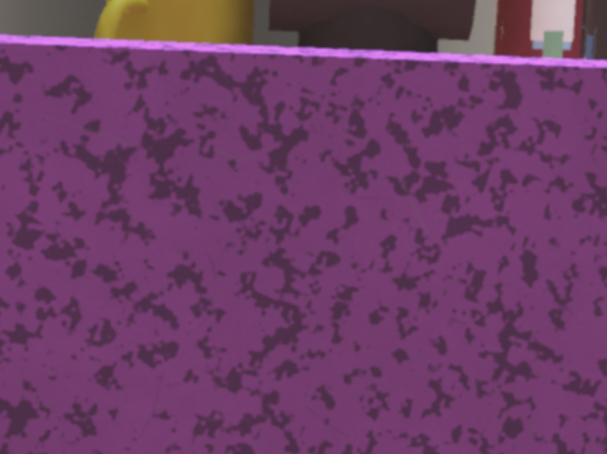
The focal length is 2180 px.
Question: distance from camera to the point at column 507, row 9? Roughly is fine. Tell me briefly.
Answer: Somewhere near 131 centimetres.

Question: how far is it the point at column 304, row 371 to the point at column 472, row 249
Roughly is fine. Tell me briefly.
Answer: My estimate is 5 centimetres.

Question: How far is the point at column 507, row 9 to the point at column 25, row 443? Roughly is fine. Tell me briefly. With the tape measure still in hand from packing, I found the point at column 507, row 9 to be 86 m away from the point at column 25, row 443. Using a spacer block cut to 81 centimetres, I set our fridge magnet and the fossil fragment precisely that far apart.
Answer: 86 m can't be right. It looks like about 86 centimetres.

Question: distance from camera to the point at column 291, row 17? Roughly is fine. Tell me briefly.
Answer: The camera is 110 centimetres from the point at column 291, row 17.

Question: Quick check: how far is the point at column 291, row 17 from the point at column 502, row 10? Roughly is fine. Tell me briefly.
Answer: ~25 centimetres

